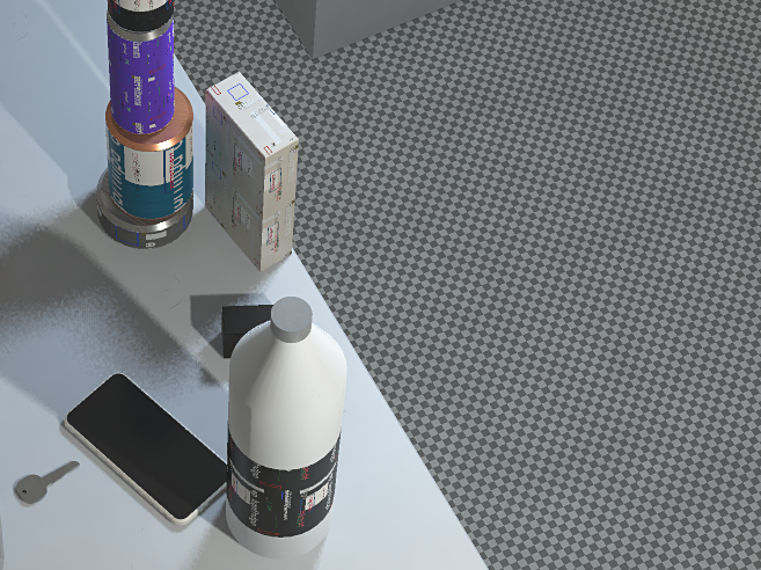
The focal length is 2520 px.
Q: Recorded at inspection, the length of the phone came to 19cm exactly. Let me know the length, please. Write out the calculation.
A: Real size = 19.0 cm (as stated)
No estimate is needed, so the answer is 19.0 cm.
